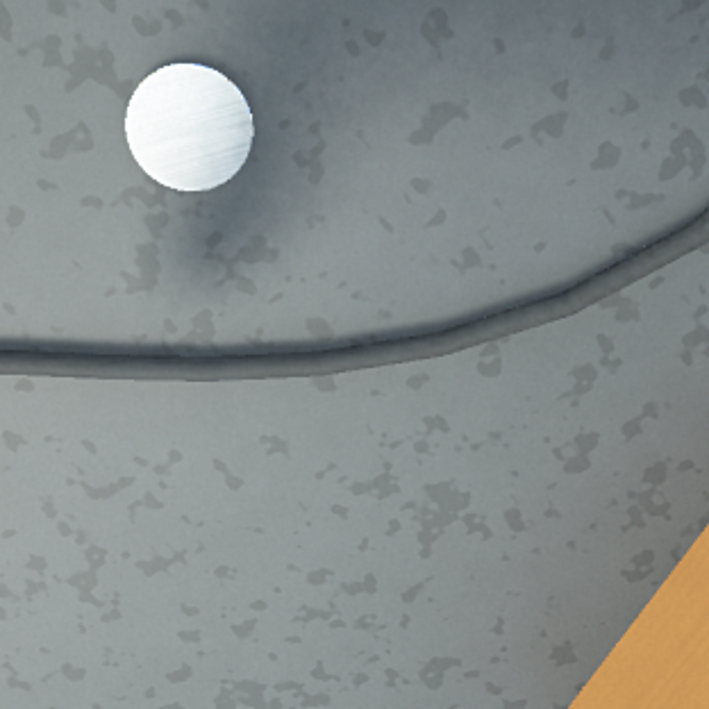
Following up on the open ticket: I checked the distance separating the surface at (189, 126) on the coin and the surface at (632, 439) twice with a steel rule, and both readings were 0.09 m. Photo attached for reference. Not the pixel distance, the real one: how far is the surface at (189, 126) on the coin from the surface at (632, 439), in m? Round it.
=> 0.09 m.
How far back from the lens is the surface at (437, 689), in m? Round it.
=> Approx. 0.19 m.
